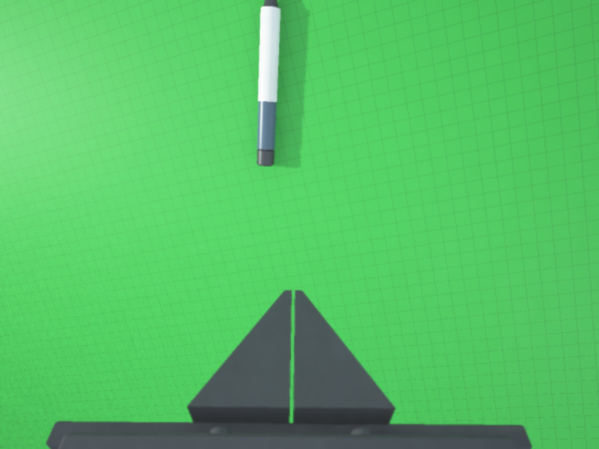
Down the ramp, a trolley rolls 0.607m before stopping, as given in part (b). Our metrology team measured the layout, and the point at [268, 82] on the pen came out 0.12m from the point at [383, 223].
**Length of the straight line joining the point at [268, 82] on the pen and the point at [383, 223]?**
From what you told me, 0.12m.

